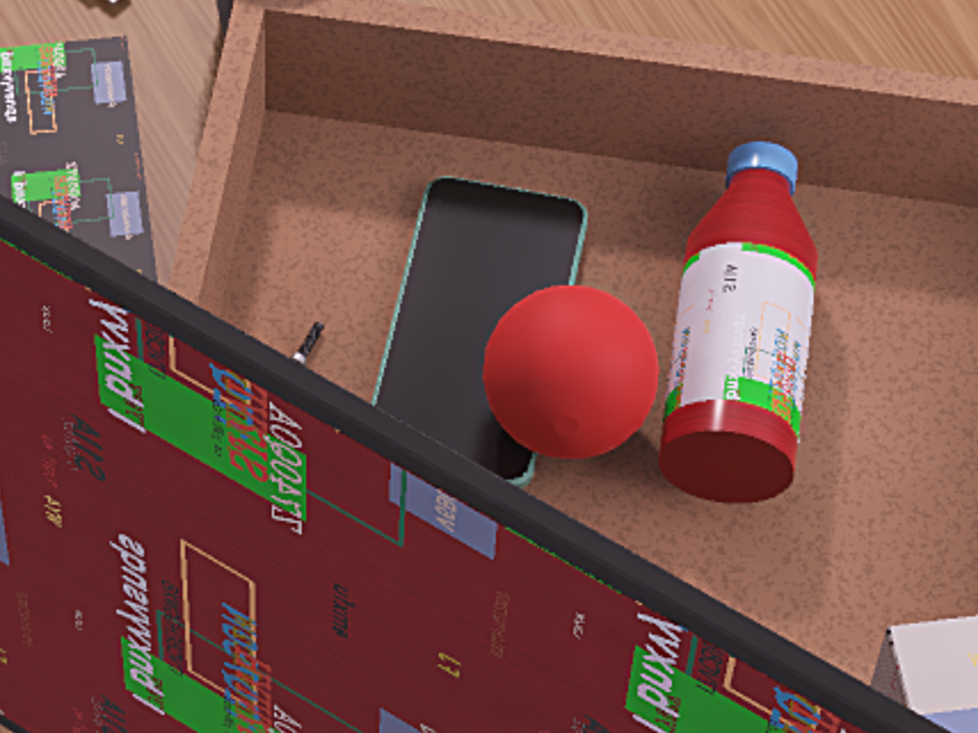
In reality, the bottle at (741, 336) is 2.1 in wide.
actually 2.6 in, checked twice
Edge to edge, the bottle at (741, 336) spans 2.6 in.
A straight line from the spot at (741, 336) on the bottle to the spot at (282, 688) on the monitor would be 18.9 in long.
